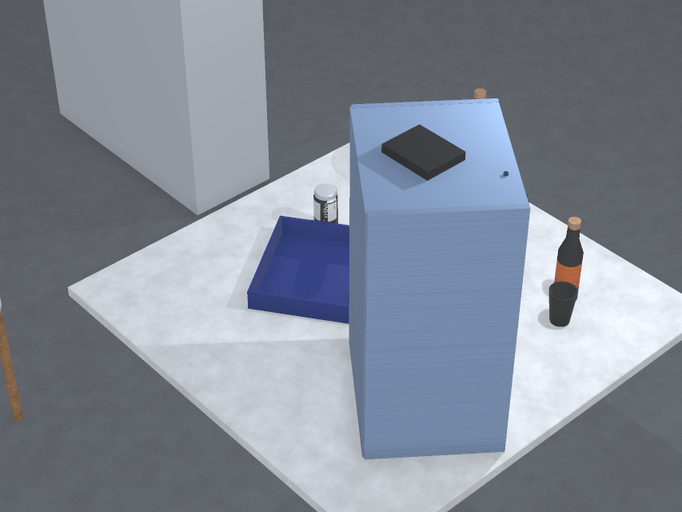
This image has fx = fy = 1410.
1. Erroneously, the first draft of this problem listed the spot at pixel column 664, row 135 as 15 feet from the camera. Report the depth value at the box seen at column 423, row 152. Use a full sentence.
The box seen at column 423, row 152 is at a depth of 8.9 feet.
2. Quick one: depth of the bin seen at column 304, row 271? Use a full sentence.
The range from the camera to the bin seen at column 304, row 271 is 11.5 feet.
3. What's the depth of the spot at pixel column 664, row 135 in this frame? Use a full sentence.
Along the camera's viewing axis, the spot at pixel column 664, row 135 is 17.1 feet out.
